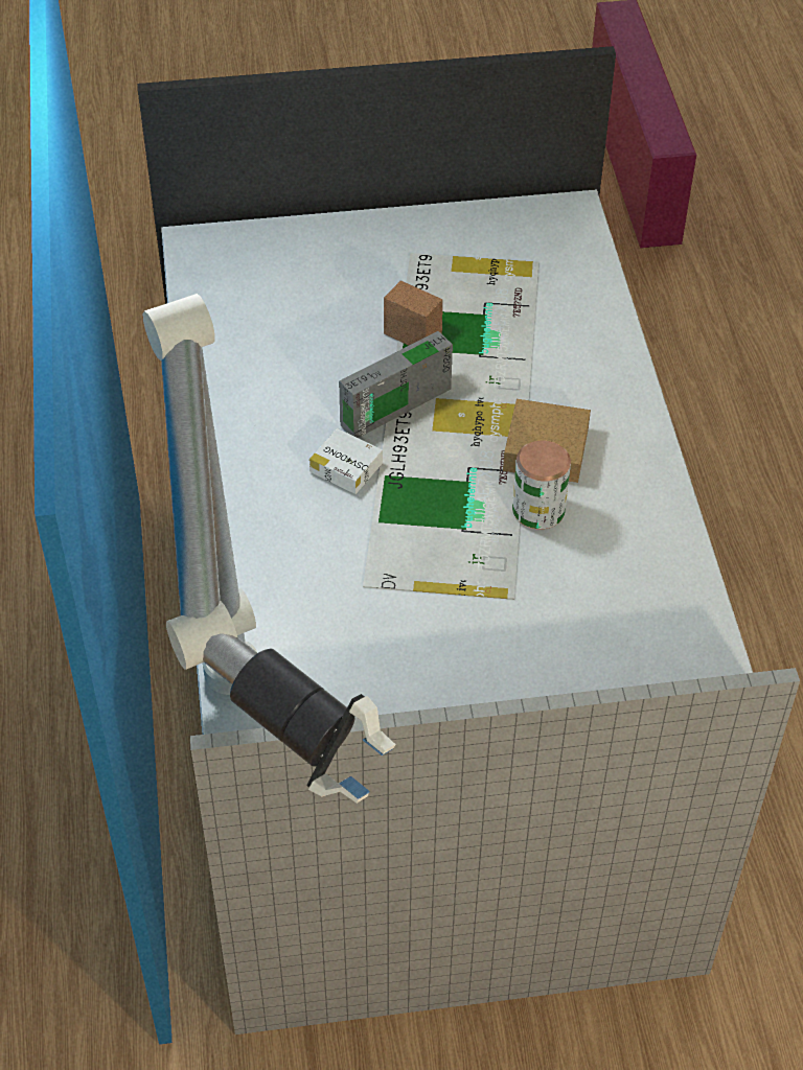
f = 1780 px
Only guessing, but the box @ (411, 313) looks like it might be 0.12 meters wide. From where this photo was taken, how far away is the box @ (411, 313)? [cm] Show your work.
Actual size ≈ 9.8 cm
Opposite edges: (383, 303), (441, 329)
Apparent size = √((441 - 383)² + (329 - 303)²) = 64 px
Distance = focal length · actual size / apparent size = 1780 · 9.8 / 64 = 272.6 cm
